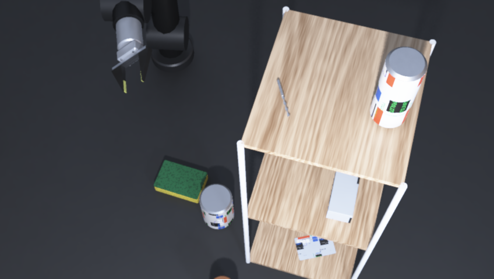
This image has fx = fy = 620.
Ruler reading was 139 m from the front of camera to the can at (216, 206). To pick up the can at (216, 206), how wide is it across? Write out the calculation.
139 m can't be right, so I'll go by the picture.
Depth ≈ 138.6 cm
Endpoints: (200, 208), (232, 204)
Span in the image = √((232 - 200)² + (208 - 204)²) = 32 px
Actual span = depth · span in the image / focal length = 138.6 · 32 / 620 = 7.2 cm
